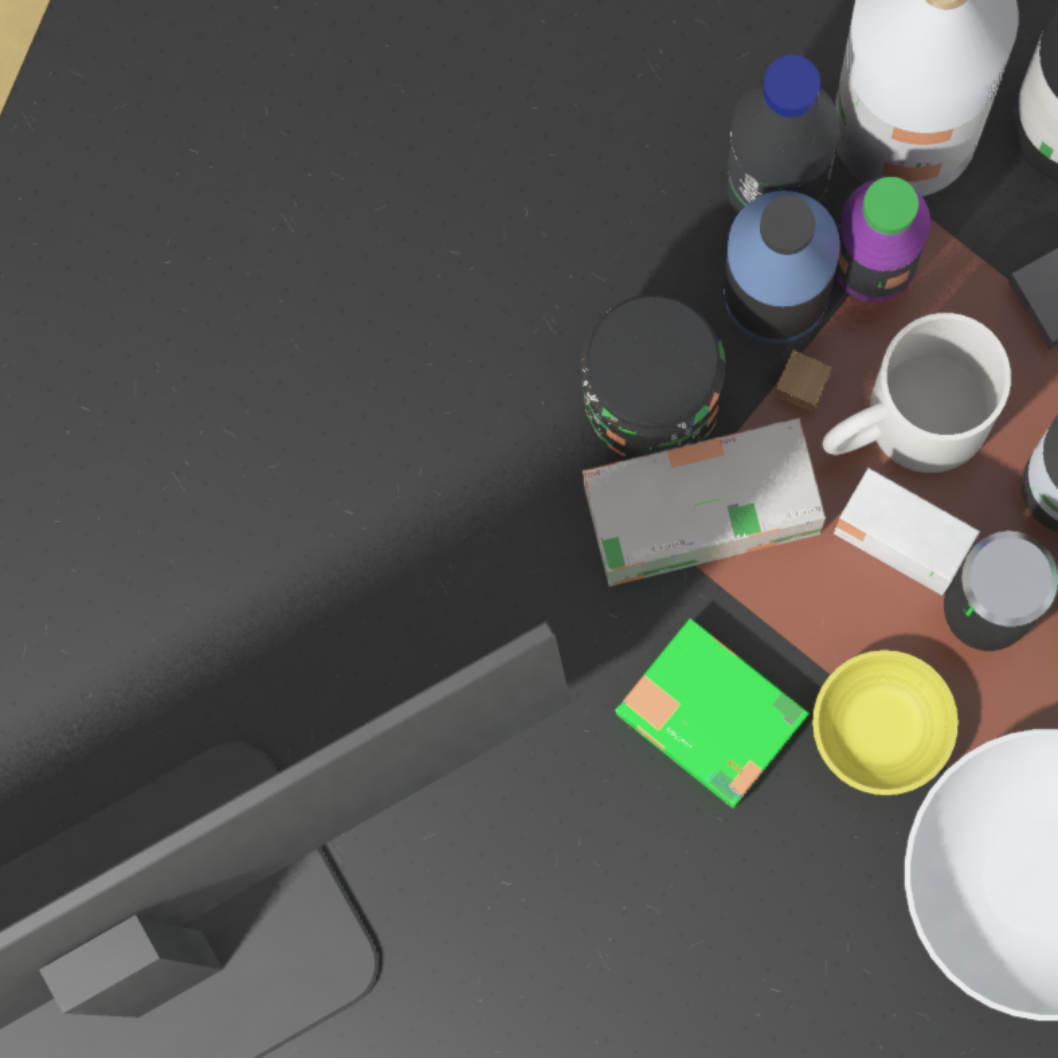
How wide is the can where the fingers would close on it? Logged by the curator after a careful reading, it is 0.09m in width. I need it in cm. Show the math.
True span ≈ 9.0 cm (from the question)
Answer: 9.0 cm
